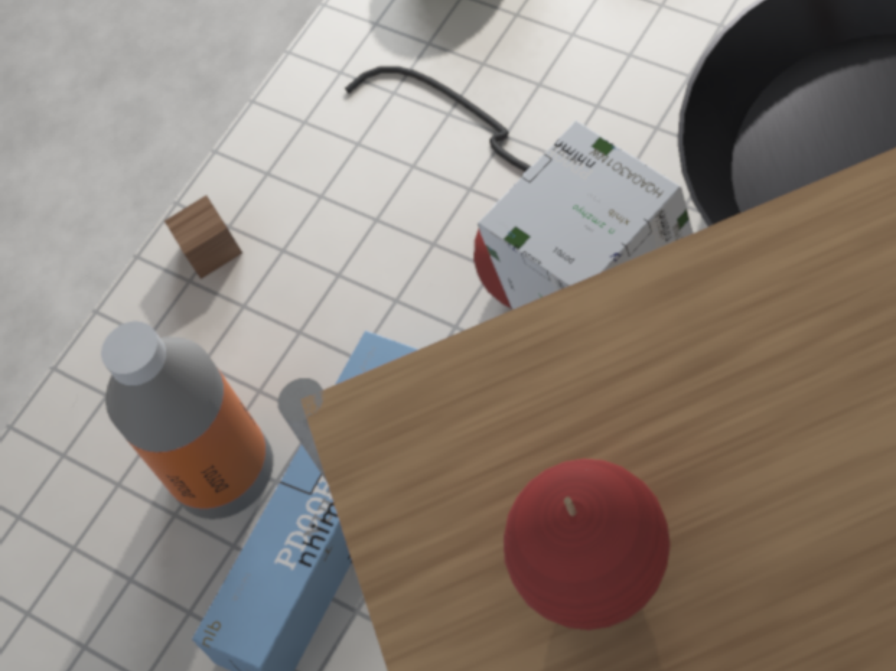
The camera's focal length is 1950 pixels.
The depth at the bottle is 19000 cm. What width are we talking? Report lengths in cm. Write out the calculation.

19000 cm can't be right, so I'll go by the picture.
Distance from the camera ~ 102.6 cm
Edges: (136, 452), (227, 383)
Apparent size = sqrt((227 - 136)**2 + (452 - 383)**2) = 114 px
Physical size = distance from the camera * apparent size / focal length = 102.6 * 114 / 1950 = 6.0 cm
